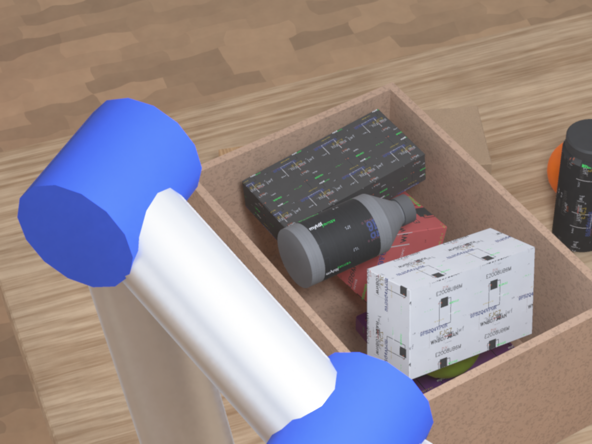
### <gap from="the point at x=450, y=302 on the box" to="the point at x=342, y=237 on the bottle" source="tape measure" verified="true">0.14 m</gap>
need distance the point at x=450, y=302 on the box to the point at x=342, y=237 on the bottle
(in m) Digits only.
0.14

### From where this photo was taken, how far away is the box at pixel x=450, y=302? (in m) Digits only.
1.76

